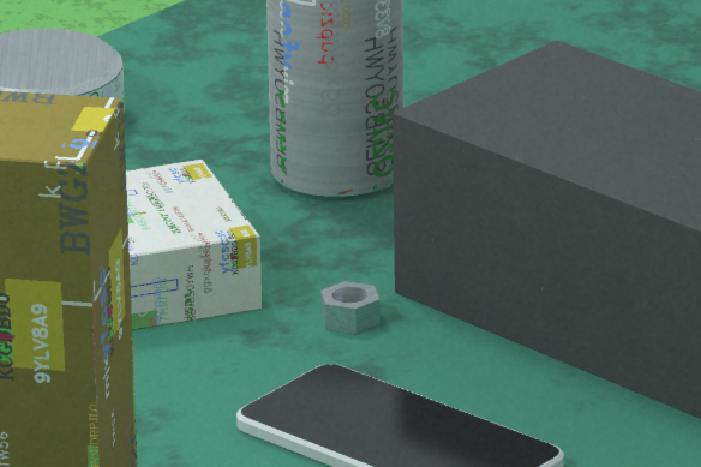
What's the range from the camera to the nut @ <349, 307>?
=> approximately 2.58 m
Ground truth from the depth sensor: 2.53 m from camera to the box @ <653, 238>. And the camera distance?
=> 2.53 m
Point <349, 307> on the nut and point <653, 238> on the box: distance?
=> approximately 0.17 m
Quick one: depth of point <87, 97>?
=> approximately 2.36 m
